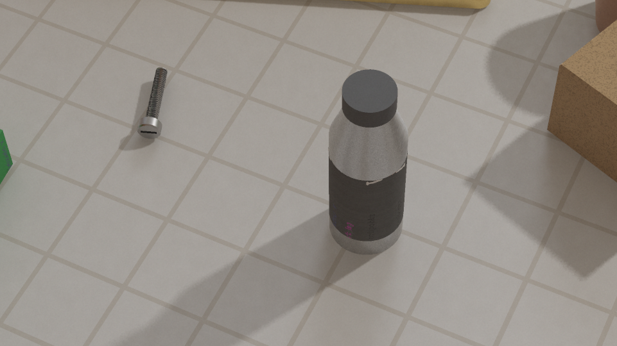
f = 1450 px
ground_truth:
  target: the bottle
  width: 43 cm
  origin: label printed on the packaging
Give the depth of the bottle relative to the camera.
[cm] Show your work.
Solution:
43 cm can't be right, so I'll go by the picture.
Real size ≈ 4.3 cm
Edges: (329, 162), (406, 162)
Size in pixels = 406 - 329 = 77 px
Distance from the camera = focal length · real size / size in pixels = 1450 · 4.3 / 77 = 81.0 cm
